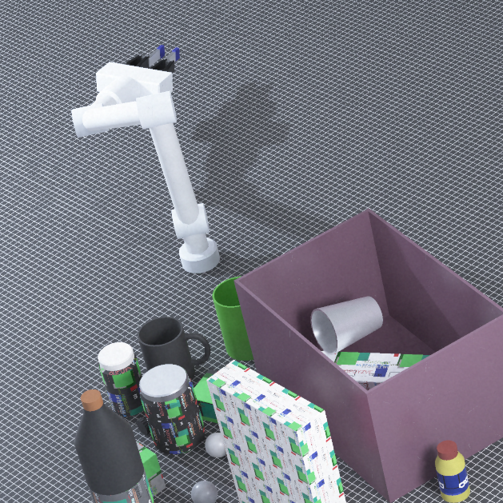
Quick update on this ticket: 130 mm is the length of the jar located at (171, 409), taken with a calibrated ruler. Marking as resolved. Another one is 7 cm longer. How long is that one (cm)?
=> 20
